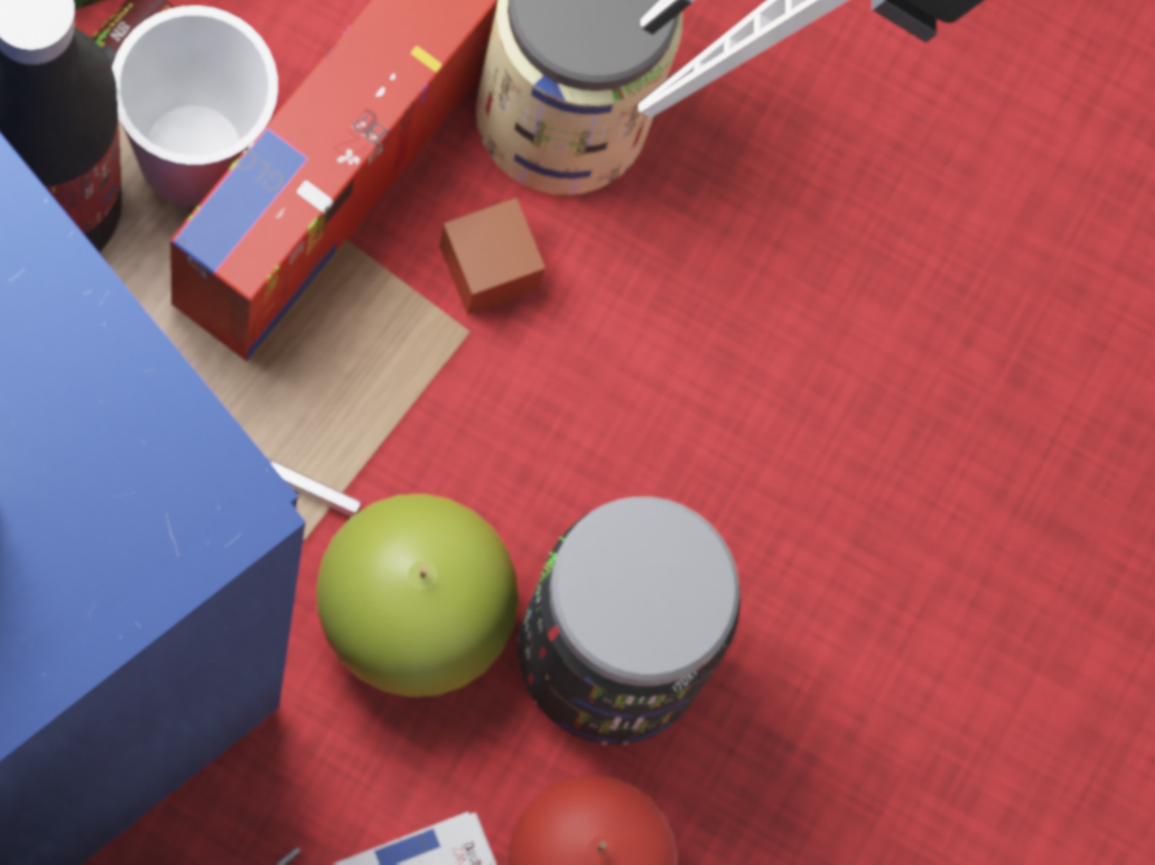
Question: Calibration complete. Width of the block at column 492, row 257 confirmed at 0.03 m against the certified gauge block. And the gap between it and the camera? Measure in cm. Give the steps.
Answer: Actual size ~ 3.0 cm (from the question)
Edges: (449, 271), (533, 241)
Size in the image = sqrt((533 - 449)**2 + (271 - 241)**2) = 89 px
Focal length ~ 4080 px
Depth = focal length * actual size / size in the image = 4080 * 3.0 / 89 = 137.5 cm
